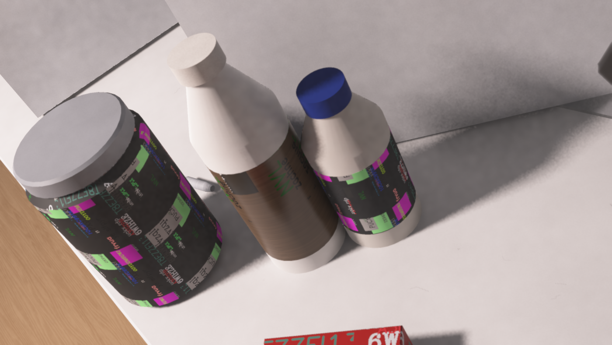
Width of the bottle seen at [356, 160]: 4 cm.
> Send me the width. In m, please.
0.04
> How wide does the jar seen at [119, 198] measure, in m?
0.066
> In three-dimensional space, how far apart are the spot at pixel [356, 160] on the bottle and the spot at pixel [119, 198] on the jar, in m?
0.114
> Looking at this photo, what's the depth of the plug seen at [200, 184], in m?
0.457
